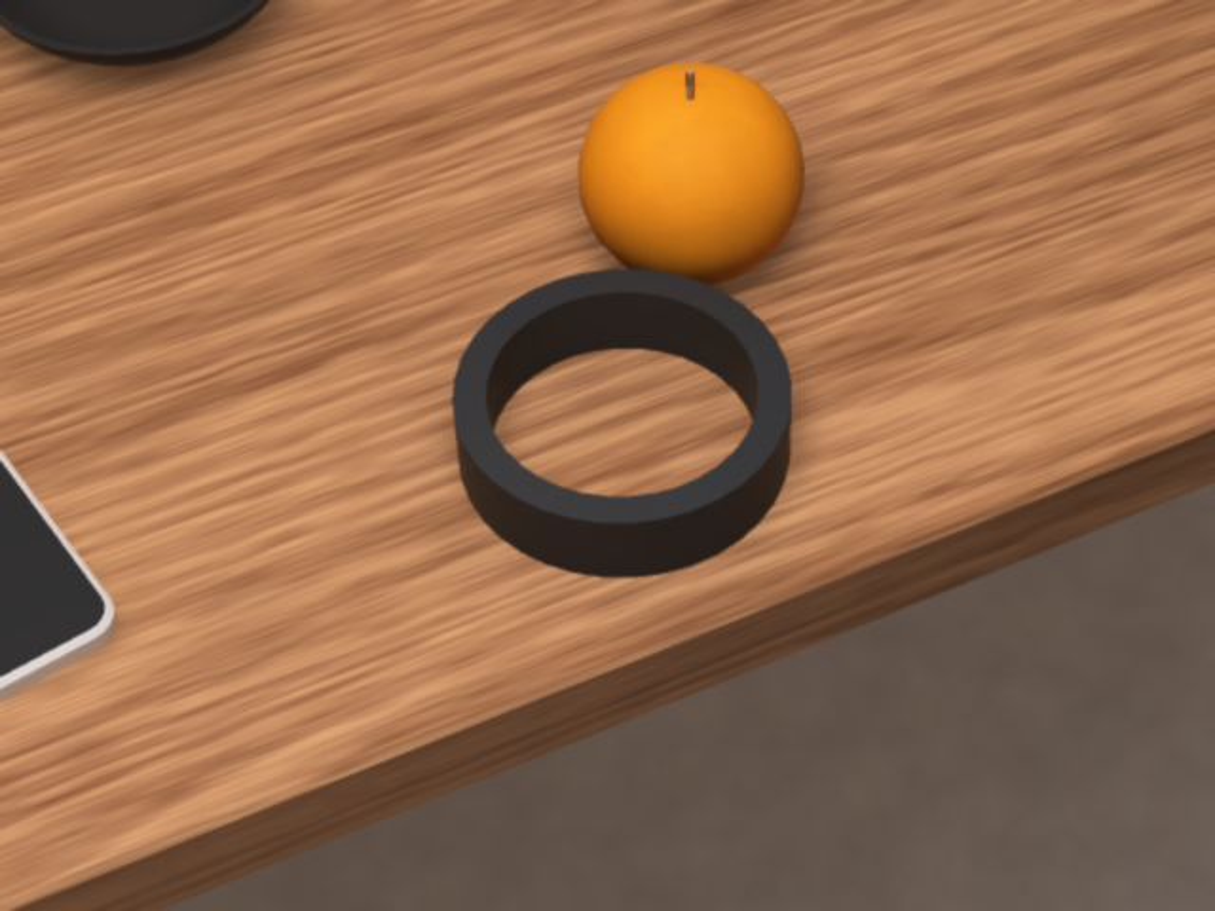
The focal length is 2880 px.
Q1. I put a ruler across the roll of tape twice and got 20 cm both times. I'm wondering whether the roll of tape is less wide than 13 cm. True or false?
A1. False.

